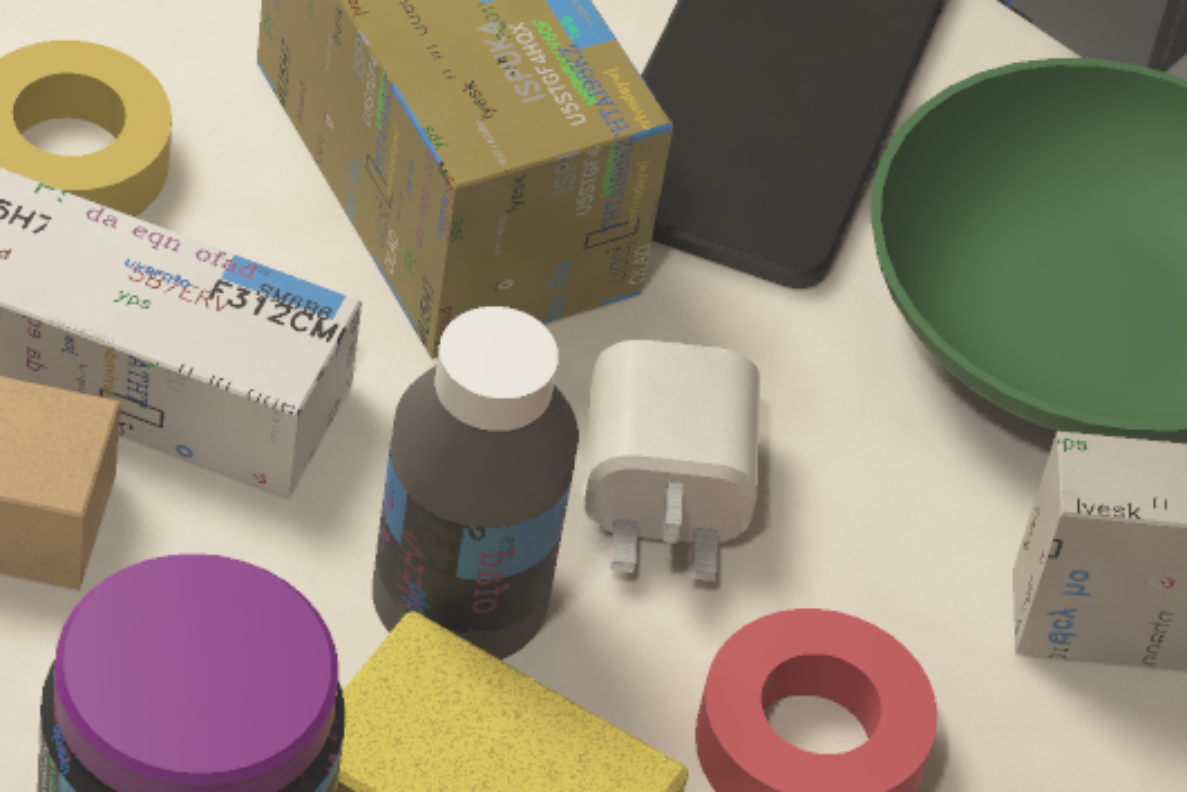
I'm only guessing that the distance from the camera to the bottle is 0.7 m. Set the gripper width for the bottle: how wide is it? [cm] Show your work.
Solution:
Depth ~ 112.0 cm
Edges: (386, 463), (569, 494)
Span in the image = sqrt((569 - 386)**2 + (494 - 463)**2) = 186 px
Focal length ~ 4370 px
Real span = depth * span in the image / focal length = 112.0 * 186 / 4370 = 4.8 cm
